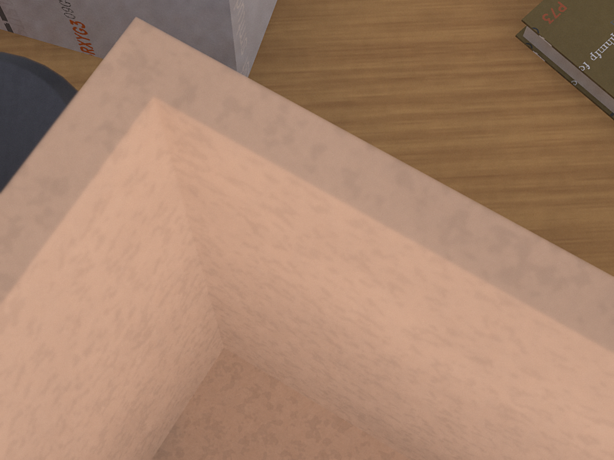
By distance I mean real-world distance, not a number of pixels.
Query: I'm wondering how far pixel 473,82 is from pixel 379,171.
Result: 207 millimetres.
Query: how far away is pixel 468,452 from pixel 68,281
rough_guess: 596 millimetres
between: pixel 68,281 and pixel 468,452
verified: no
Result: 126 millimetres.
